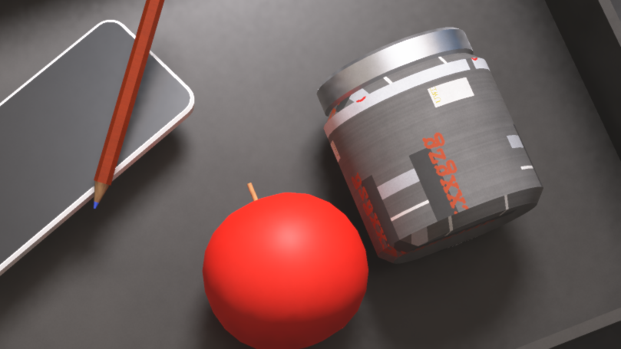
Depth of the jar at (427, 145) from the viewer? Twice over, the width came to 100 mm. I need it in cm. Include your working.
Real size = 10.0 cm (your figure)
Endpoints: (345, 177), (506, 108)
Apparent size = √((506 - 345)² + (177 - 108)²) = 175 px
Focal length ≈ 1750 px
Distance = focal length · real size / apparent size = 1750 · 10.0 / 175 = 100.0 cm
